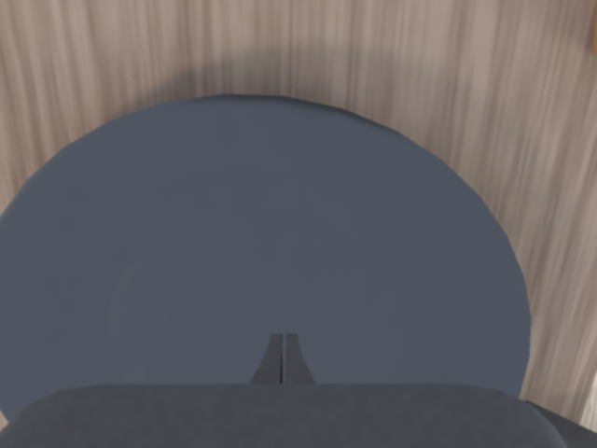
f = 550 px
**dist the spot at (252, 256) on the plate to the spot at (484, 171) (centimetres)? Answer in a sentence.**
The segment joining the spot at (252, 256) on the plate and the spot at (484, 171) has a length of 11.5 cm.

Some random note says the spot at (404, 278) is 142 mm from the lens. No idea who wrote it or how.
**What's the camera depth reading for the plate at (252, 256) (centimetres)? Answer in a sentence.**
The depth of the plate at (252, 256) is 26.4 cm.

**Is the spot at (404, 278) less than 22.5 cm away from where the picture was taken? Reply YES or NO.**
NO

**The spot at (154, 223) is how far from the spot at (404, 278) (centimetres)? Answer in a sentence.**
The direct distance between the spot at (404, 278) and the spot at (154, 223) works out to 12.2 cm.

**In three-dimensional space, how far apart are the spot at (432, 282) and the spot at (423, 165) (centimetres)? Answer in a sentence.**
In the real scene, the spot at (432, 282) and the spot at (423, 165) are separated by 6.6 cm, point to point.

